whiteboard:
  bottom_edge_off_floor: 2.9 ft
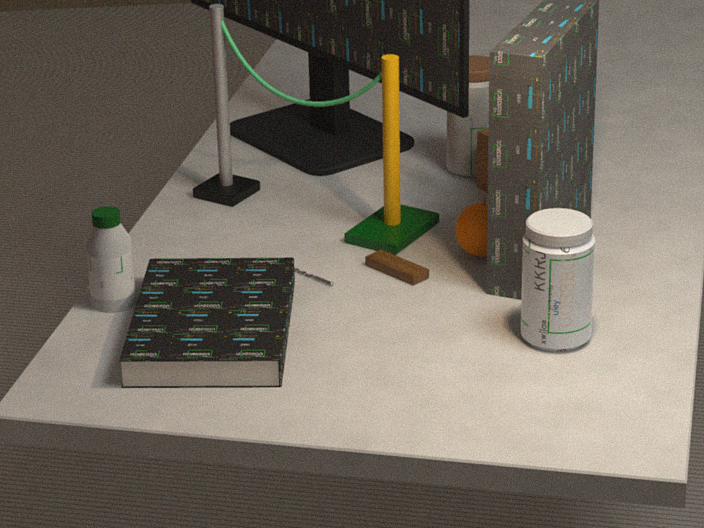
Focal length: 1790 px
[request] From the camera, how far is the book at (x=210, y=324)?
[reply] 6 ft
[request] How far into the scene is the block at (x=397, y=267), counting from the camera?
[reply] 6.5 ft
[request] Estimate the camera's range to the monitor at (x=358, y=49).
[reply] 7.3 ft
